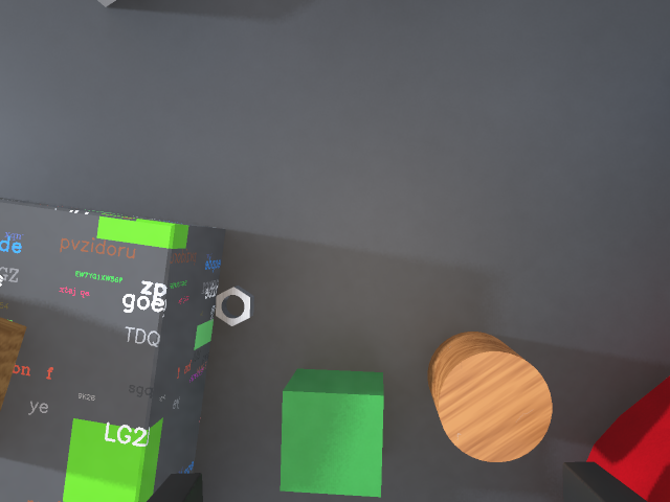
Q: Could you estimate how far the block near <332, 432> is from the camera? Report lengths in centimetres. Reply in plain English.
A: Along the camera's viewing axis, the block near <332, 432> is 17.9 centimetres out.
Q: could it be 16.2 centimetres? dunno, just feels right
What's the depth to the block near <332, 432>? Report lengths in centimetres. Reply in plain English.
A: Relative to the camera, the block near <332, 432> sits at a depth of 17.9 centimetres.
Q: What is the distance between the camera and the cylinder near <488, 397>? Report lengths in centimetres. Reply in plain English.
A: The z-distance from the camera to the cylinder near <488, 397> is 16.8 centimetres.
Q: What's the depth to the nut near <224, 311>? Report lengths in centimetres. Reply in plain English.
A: Relative to the camera, the nut near <224, 311> sits at a depth of 21 centimetres.
